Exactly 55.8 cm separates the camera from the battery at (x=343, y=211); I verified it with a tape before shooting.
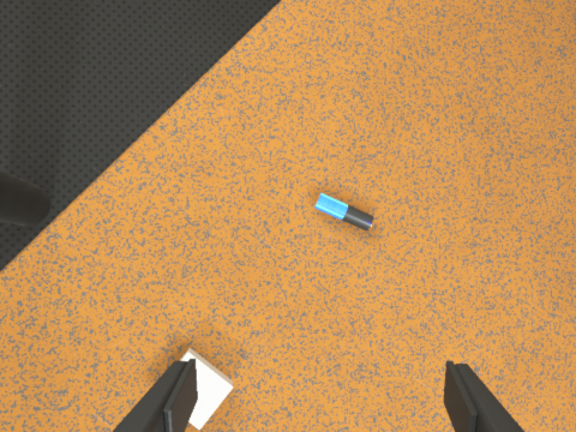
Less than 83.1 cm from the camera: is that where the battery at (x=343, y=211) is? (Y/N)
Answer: Y
